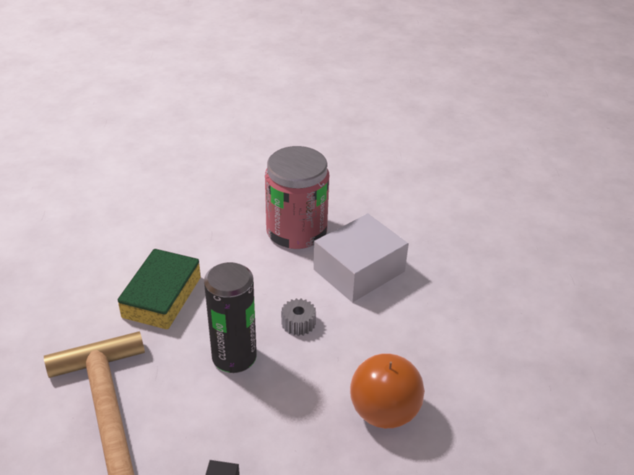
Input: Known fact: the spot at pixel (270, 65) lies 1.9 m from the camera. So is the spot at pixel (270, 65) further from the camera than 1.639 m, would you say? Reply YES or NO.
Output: YES
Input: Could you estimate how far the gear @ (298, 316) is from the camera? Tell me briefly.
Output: Depth: 1.219 m.
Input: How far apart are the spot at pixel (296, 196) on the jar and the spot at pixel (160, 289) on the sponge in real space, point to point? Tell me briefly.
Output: Straight line: 0.274 m.
